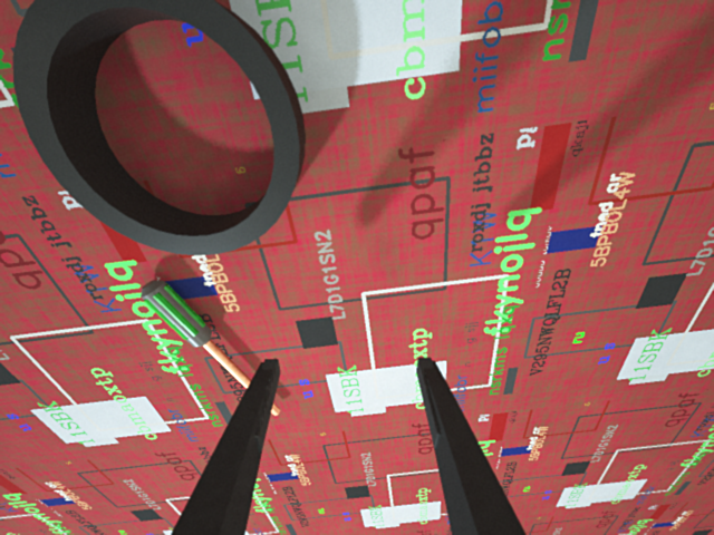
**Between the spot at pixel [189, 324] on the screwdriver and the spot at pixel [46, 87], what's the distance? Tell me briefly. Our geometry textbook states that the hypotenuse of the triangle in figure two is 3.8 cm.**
Close to 11.5 cm.

